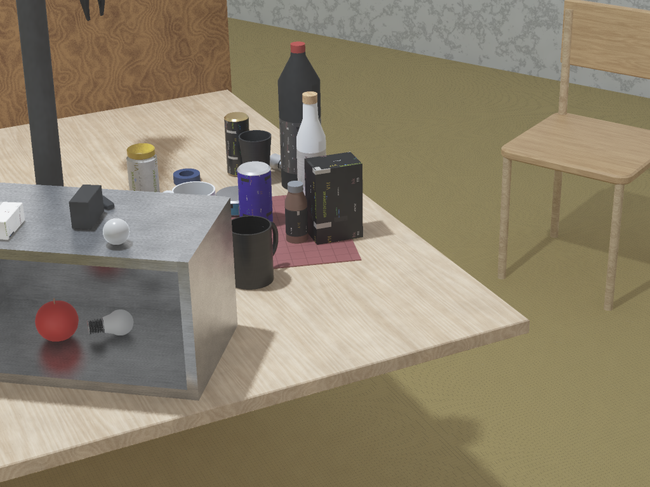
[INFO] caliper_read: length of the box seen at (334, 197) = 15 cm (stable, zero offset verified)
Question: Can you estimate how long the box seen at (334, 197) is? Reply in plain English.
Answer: According to the information above, 15 cm.

